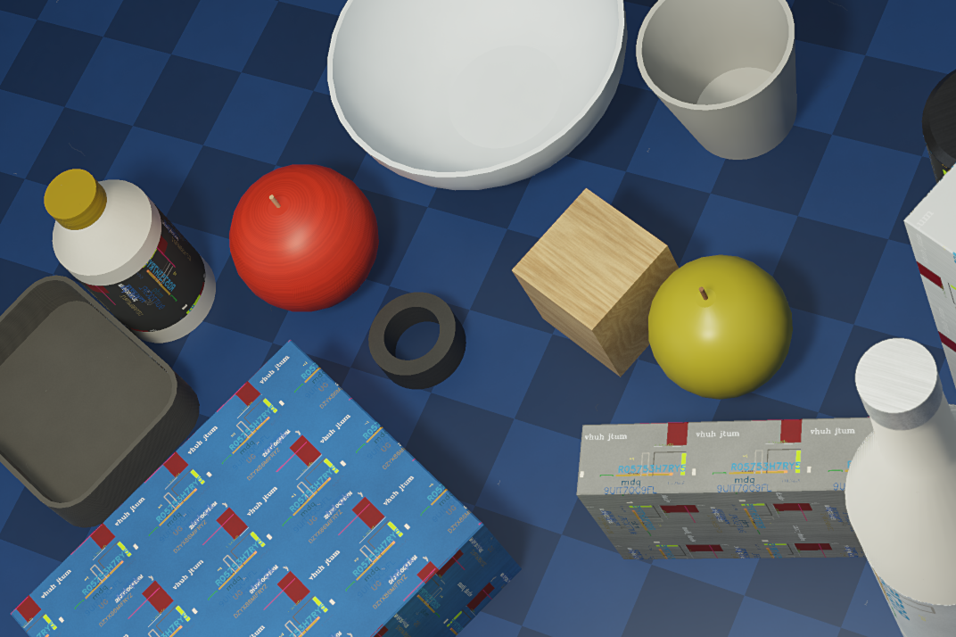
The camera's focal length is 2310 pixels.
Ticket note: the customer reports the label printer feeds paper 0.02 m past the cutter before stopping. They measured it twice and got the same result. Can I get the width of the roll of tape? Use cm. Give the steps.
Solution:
Distance ≈ 124.4 cm
Opposite edges: (381, 367), (453, 313)
Size in the image = √((453 - 381)² + (367 - 313)²) = 90 px
True size = distance × size in the image / focal length = 124.4 × 90 / 2310 = 4.8 cm
